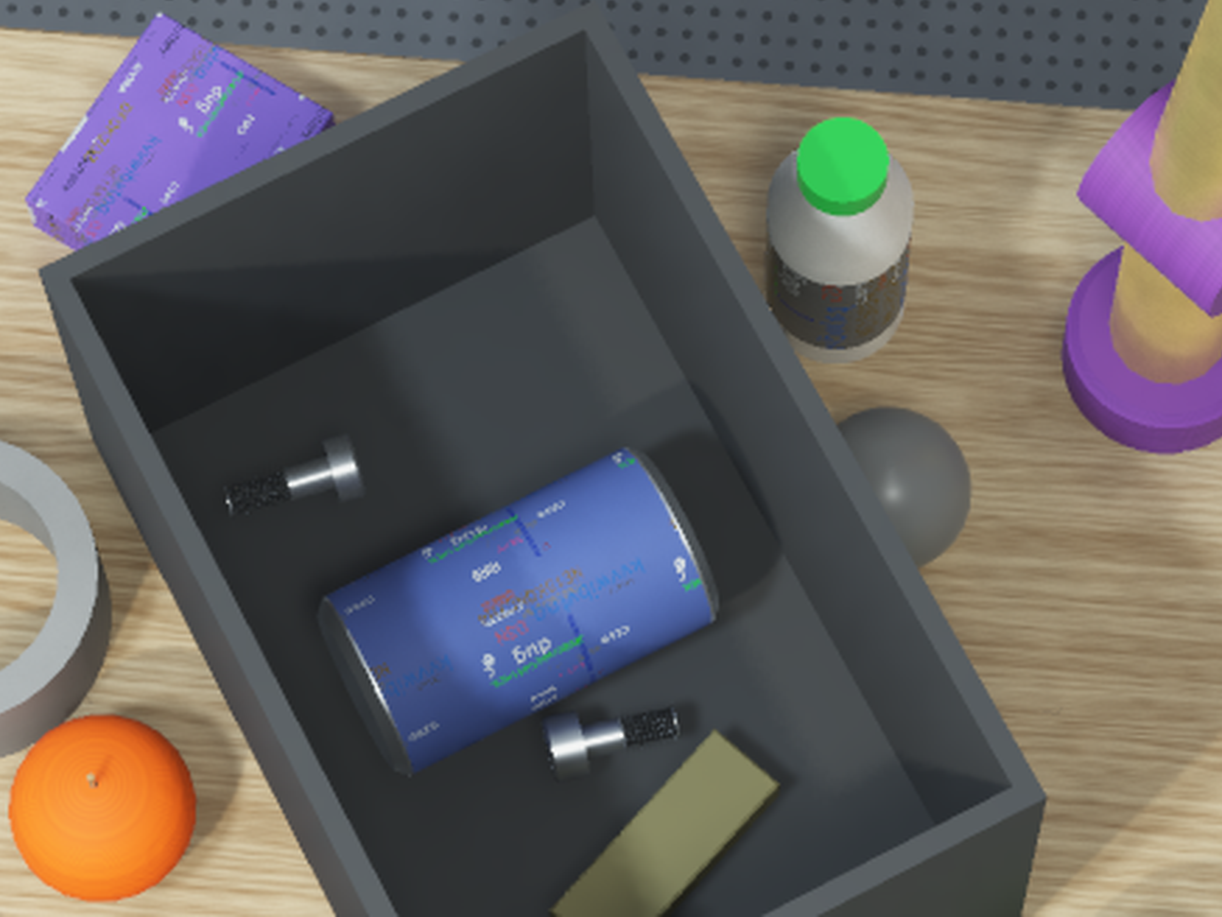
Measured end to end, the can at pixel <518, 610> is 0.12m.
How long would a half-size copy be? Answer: 0.06m
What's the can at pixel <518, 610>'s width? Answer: 0.06m
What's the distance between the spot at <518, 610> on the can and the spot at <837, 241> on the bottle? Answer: 0.16m
